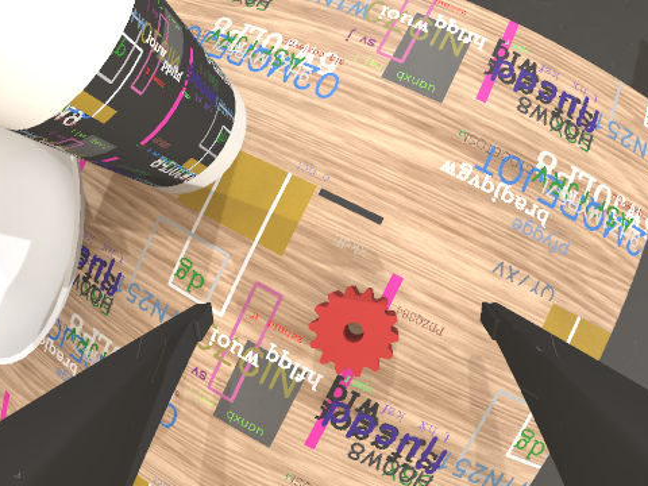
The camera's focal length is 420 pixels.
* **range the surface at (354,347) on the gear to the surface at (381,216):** 2 inches.
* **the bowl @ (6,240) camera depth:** 8 inches.
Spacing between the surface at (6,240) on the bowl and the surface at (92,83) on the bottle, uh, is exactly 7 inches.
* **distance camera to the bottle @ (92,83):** 4 inches.
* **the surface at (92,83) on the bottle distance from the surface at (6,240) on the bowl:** 7 inches.
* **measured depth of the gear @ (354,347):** 6 inches.
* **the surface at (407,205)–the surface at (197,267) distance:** 4 inches.
